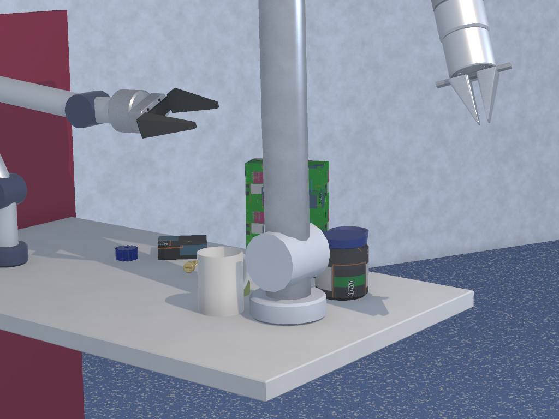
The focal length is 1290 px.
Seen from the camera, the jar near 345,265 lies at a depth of 2.1 metres.
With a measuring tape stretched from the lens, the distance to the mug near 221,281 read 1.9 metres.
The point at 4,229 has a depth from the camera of 2.2 metres.
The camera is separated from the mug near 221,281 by 1.9 metres.
